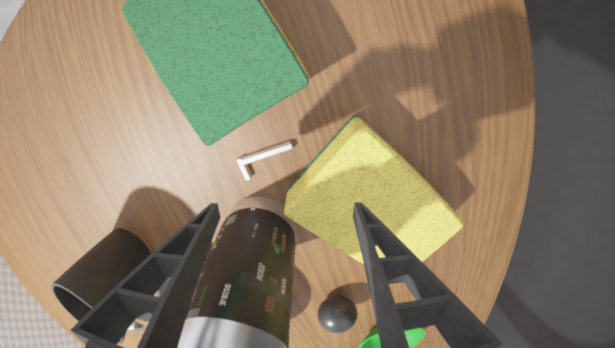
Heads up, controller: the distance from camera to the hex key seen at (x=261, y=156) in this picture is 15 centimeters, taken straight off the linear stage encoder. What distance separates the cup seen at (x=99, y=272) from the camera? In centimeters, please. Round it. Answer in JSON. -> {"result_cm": 13}
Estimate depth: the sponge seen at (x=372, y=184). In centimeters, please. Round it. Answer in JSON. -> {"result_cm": 13}
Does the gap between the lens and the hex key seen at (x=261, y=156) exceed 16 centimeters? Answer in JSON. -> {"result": false}
